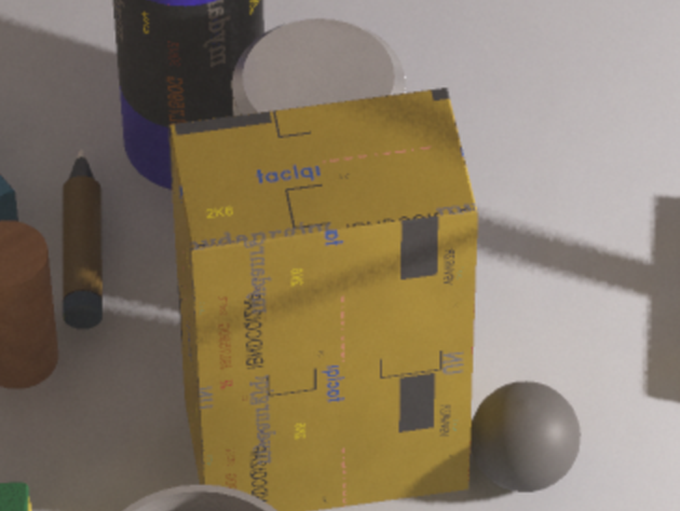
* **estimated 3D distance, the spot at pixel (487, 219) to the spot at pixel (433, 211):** 0.22 meters.
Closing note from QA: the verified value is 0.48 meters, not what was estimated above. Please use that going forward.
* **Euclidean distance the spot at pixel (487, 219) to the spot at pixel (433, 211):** 0.48 meters.
